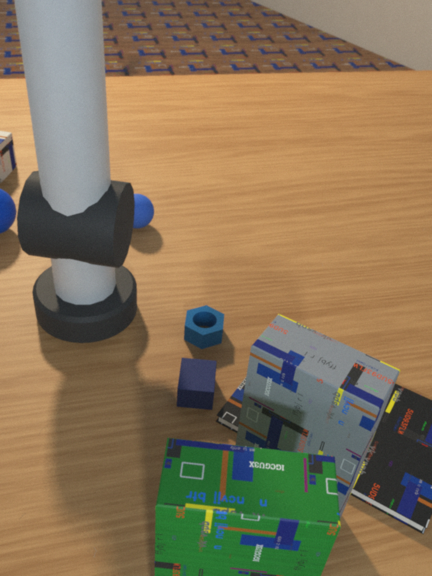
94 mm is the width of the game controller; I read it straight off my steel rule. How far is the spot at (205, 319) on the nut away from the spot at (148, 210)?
~182 mm
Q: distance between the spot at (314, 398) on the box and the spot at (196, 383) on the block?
~187 mm
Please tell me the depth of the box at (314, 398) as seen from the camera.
~363 mm
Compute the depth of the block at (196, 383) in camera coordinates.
~532 mm
